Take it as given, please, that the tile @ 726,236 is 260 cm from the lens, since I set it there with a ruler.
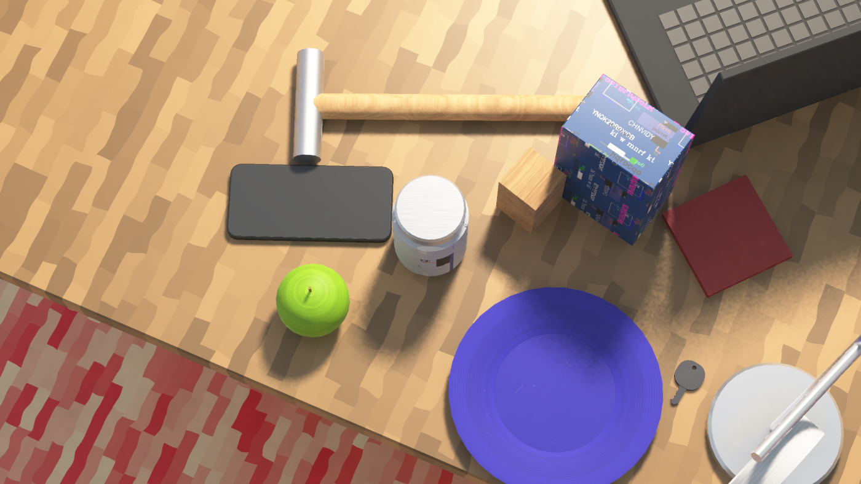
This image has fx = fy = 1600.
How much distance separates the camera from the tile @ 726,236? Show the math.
Depth = 260.0 cm (from the question)
There's nothing to calculate: the depth is 260.0 cm.
